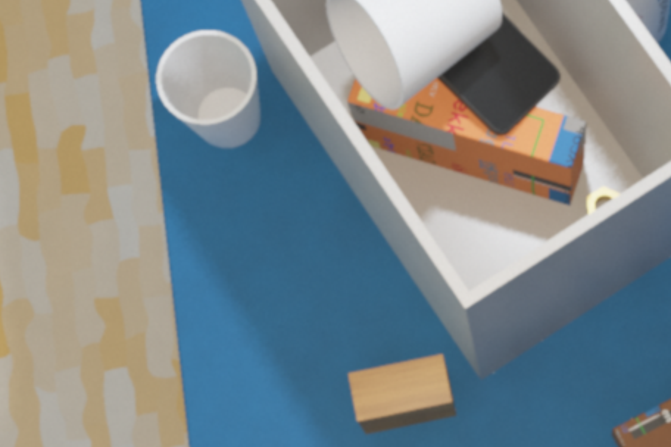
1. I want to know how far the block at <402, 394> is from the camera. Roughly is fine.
about 1.19 m
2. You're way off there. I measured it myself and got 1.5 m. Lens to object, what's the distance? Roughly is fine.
1.5 m
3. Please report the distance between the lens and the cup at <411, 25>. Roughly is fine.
about 1.38 m
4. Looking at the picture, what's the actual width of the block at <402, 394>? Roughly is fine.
about 0.09 m
